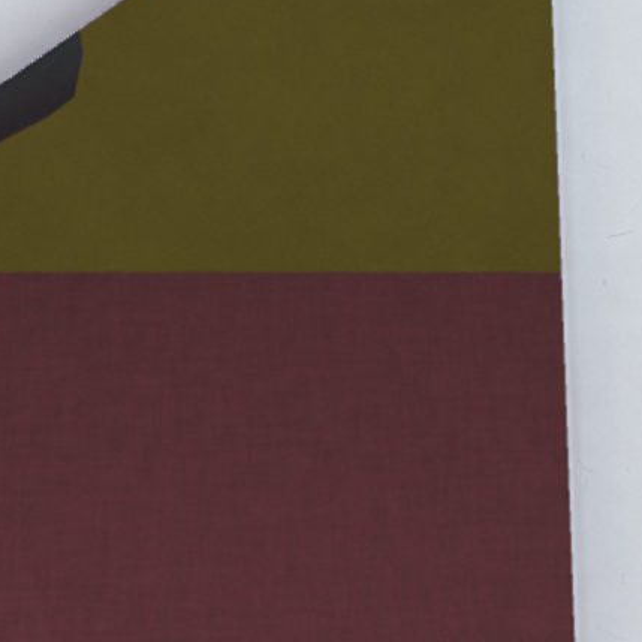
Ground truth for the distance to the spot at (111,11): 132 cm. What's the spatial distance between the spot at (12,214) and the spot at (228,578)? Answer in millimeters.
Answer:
Roughly 112mm
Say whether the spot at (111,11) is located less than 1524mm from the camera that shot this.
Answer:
Yes
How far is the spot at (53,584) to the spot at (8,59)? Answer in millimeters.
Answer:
Roughly 382mm
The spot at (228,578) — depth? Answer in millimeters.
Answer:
Roughly 1297mm
